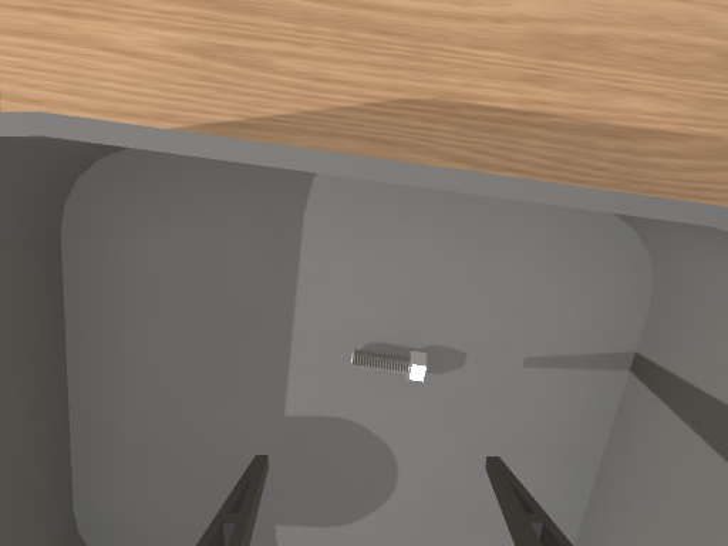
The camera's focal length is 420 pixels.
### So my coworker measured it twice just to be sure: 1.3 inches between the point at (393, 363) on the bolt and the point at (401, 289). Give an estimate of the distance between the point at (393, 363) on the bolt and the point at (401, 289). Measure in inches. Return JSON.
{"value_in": 1.3}

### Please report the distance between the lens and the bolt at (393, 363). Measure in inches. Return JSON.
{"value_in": 7.3}

